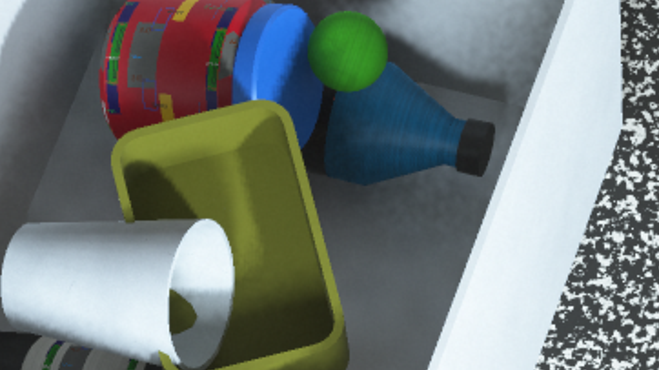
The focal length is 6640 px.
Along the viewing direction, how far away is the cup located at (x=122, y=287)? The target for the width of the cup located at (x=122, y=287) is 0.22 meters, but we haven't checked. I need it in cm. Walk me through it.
Real size ~ 6.8 cm
Endpoints: (117, 221), (117, 354)
Size in the image = 354 - 221 = 133 px
Depth = focal length * real size / size in the image = 6640 * 6.8 / 133 = 339.5 cm
